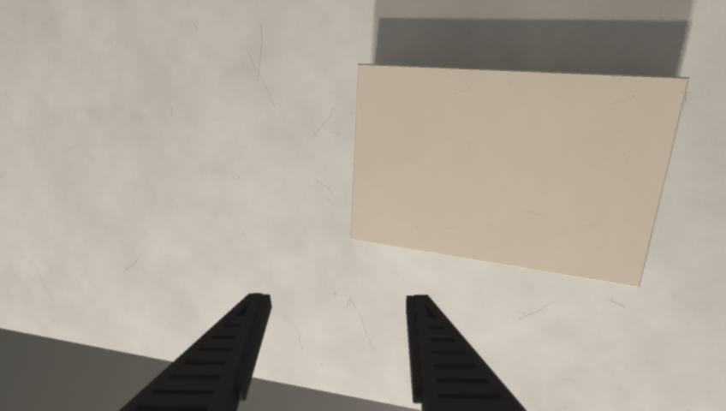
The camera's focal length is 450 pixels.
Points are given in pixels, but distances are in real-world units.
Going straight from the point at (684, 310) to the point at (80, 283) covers 504mm.
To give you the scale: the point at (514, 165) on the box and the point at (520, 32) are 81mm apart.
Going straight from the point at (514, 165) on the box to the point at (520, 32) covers 81mm.
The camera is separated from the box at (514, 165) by 254mm.
